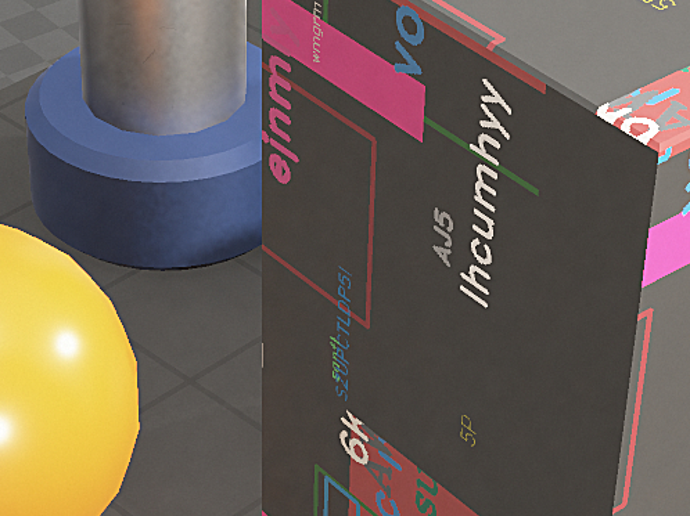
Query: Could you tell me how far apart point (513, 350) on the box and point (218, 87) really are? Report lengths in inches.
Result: I get 9.2 inches.
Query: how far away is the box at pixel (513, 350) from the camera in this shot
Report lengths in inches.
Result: It's about 14.4 inches away.
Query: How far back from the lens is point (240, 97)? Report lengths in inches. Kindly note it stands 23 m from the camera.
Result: I think there's been a mix-up: it looks like 23.4 inches, not 23 m.
